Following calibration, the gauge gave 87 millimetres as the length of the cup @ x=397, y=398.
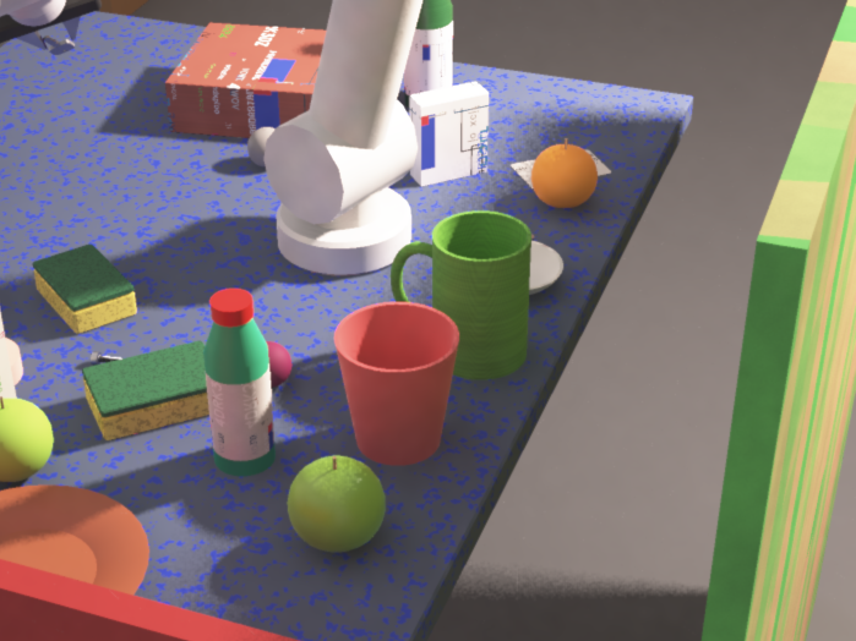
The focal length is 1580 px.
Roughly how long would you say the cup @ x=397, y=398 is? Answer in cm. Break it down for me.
Real span ≈ 8.7 cm (from the question)
No estimate is needed, so the answer is 8.7 cm.
